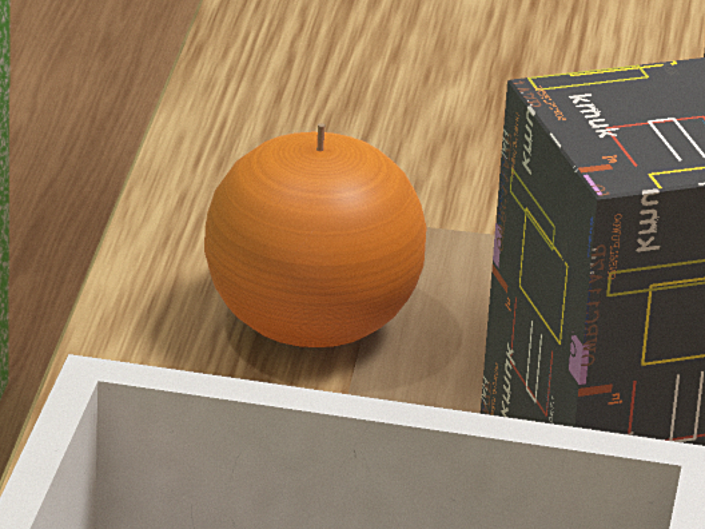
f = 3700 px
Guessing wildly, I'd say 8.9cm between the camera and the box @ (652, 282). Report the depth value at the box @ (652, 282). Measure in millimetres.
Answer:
Close to 1116 mm.
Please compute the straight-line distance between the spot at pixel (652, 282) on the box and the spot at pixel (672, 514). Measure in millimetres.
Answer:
That's roughly 84 mm.
